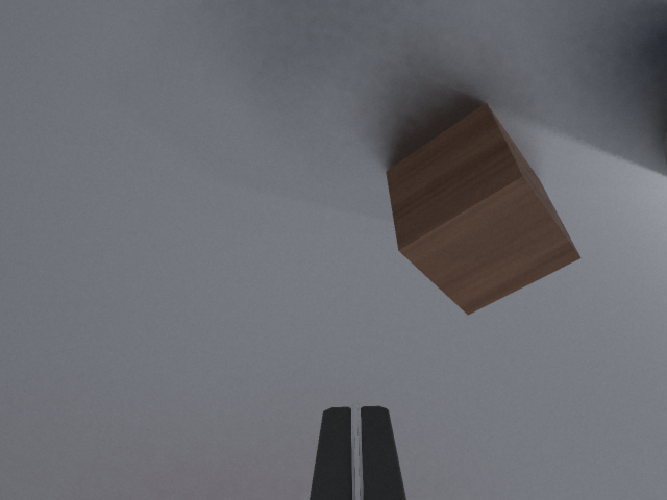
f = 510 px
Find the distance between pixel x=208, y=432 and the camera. about 272 mm
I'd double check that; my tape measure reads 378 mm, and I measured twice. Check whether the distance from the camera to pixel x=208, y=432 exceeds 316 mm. yes
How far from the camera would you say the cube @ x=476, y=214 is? about 173 mm
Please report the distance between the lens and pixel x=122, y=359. about 313 mm
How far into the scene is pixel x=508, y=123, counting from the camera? about 205 mm
